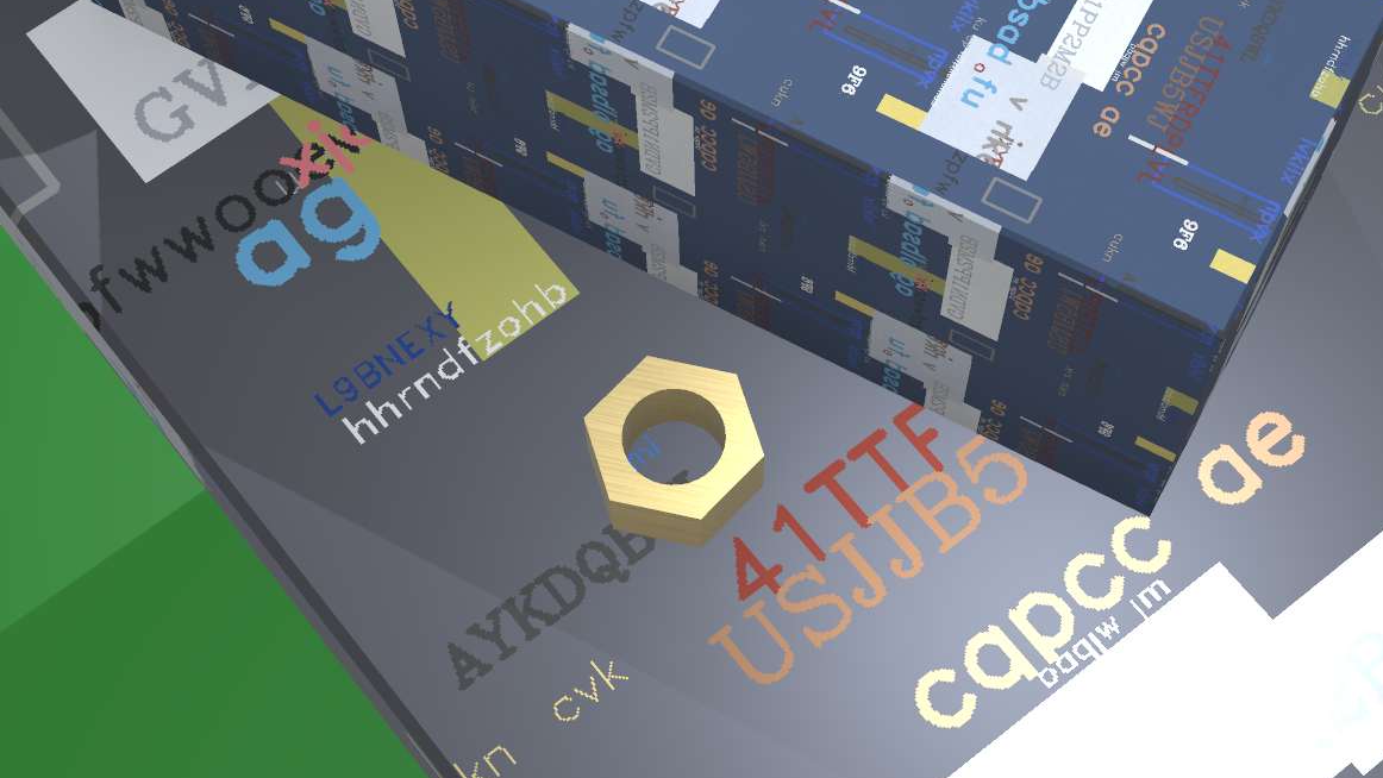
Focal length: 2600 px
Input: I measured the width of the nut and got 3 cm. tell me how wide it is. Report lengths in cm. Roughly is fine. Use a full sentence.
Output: The nut measures 3 cm across.
